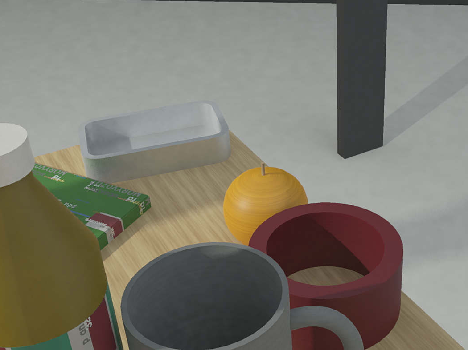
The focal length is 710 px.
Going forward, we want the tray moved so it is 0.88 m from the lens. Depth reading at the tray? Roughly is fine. 0.69 m
